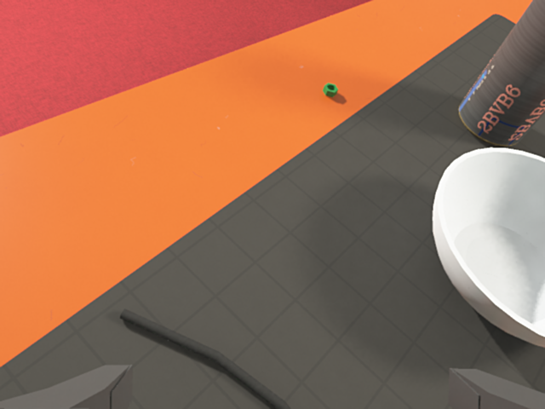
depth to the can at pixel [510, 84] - 32 centimetres.
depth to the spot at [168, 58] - 146 centimetres.
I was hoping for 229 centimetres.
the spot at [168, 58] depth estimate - 146 centimetres.
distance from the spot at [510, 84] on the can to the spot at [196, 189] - 22 centimetres.
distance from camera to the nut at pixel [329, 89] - 35 centimetres.
